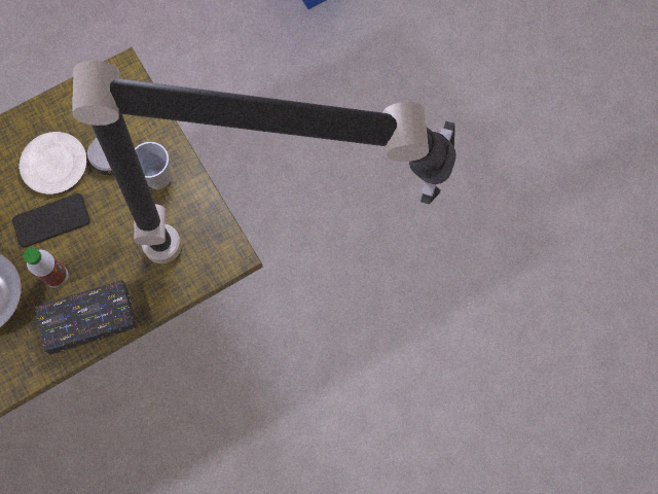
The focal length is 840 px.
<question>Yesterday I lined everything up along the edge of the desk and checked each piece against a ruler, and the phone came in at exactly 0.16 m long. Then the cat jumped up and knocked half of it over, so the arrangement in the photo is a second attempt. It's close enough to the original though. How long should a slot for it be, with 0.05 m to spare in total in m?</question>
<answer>0.21</answer>
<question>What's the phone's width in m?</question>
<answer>0.08</answer>
